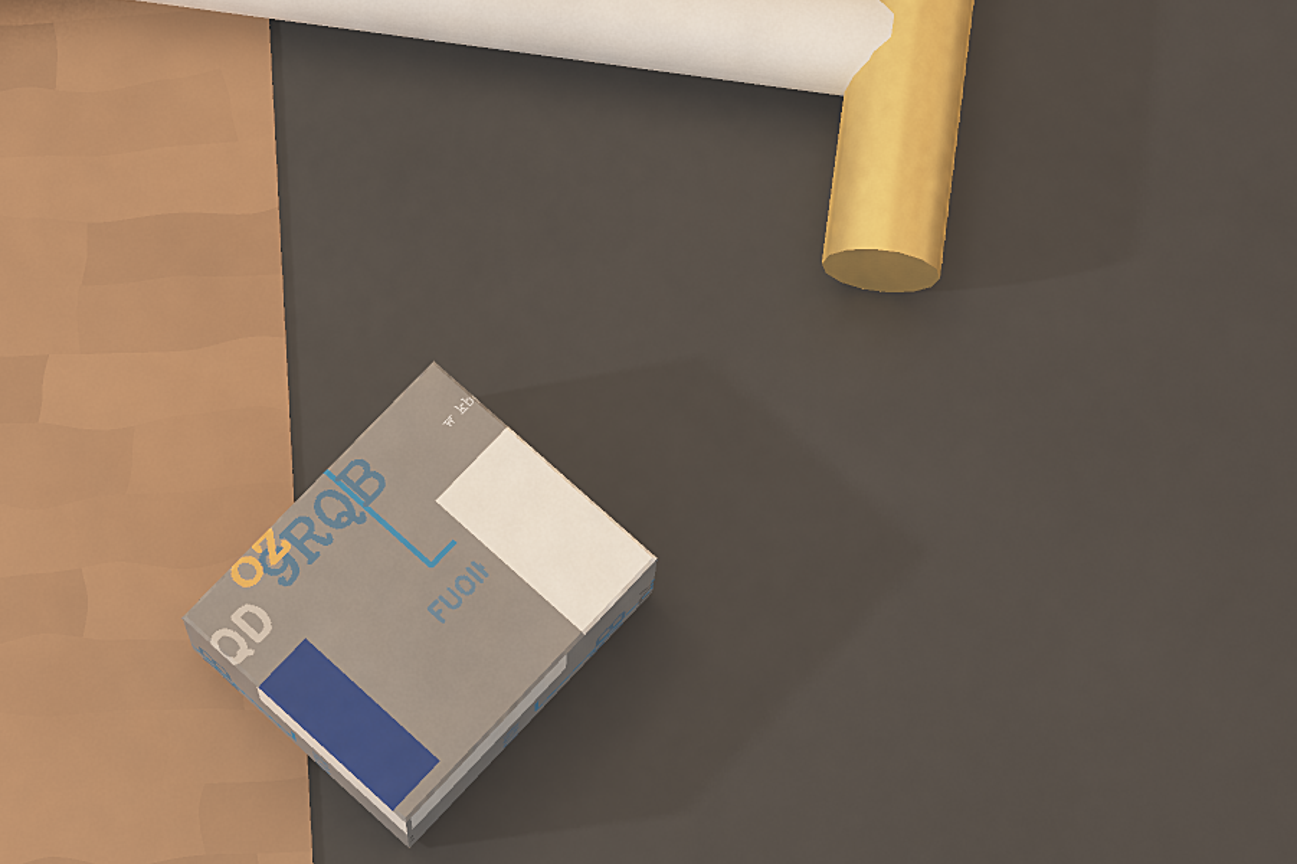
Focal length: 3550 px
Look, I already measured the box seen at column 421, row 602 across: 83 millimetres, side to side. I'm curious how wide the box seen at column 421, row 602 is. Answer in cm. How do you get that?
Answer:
True size ≈ 8.3 cm (given)
So the width is 8.3 cm.
